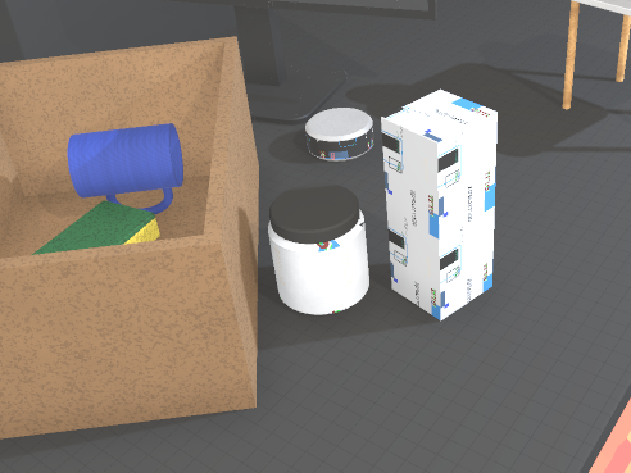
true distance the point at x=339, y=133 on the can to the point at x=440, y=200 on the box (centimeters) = 34
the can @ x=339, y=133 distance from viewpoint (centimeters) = 96
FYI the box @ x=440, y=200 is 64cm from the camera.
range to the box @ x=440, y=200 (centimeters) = 64
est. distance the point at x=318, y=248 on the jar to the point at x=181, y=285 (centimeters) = 15
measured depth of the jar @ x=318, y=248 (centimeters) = 69
